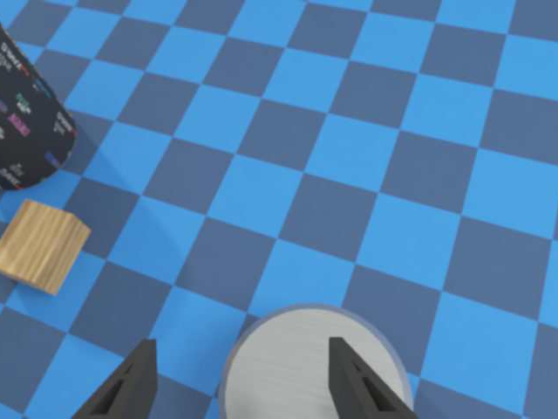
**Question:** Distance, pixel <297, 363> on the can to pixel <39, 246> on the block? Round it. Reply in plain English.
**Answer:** Roughly 16 cm.

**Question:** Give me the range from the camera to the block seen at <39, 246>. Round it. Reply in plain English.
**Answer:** The block seen at <39, 246> sits about 27 cm away.

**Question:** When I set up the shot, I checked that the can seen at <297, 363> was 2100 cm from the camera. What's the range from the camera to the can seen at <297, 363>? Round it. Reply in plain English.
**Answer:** That 2100 cm doesn't fit this picture. I'd estimate 22 cm.

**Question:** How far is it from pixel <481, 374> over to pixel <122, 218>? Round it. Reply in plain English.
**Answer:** roughly 22 cm

